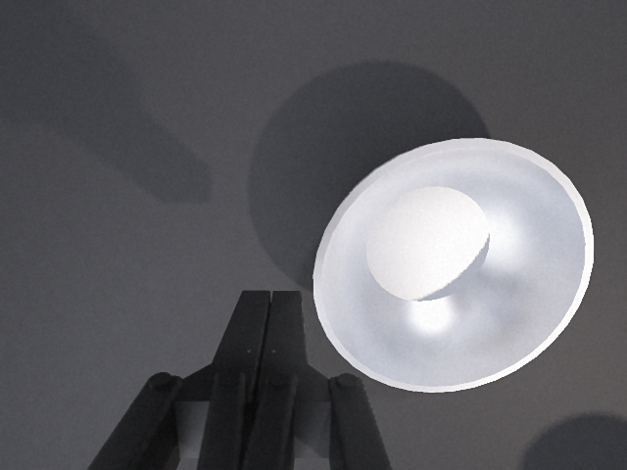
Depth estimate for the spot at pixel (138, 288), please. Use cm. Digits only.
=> 19.5
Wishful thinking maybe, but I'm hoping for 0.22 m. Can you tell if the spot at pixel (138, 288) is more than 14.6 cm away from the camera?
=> yes
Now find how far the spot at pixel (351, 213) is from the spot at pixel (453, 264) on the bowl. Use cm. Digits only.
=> 5.9
